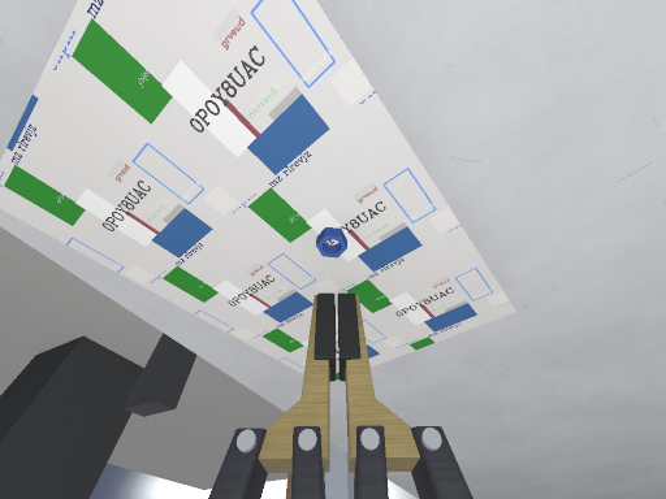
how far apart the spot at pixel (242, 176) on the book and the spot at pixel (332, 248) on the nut Approx. 0.039 metres
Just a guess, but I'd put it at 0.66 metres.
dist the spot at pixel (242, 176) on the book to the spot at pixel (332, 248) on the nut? Approx. 0.039 metres
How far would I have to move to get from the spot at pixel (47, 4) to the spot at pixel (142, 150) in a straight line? Approx. 0.036 metres
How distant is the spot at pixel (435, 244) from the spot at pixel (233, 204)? Approx. 0.073 metres
